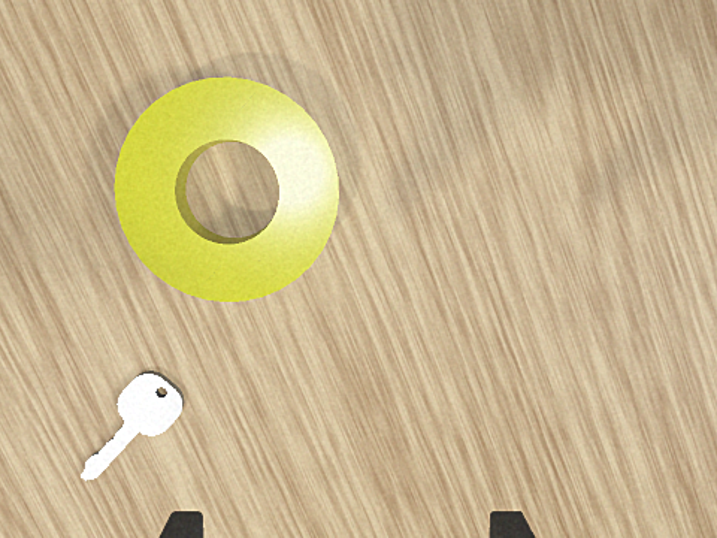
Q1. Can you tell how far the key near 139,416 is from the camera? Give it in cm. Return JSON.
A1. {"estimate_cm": 22.4}

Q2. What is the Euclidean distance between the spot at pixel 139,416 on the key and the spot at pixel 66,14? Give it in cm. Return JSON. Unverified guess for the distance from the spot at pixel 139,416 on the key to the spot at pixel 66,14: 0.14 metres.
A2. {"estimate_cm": 13.5}

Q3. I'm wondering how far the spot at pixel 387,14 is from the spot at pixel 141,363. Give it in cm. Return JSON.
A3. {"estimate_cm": 14.4}

